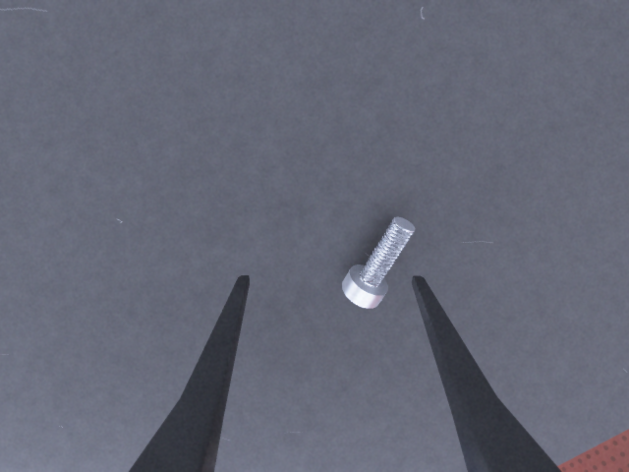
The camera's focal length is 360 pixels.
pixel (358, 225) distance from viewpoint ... 155 mm.
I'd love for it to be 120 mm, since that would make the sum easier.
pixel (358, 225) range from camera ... 155 mm.
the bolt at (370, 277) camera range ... 154 mm.
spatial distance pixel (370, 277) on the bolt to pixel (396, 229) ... 26 mm.
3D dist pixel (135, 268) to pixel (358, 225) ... 104 mm.
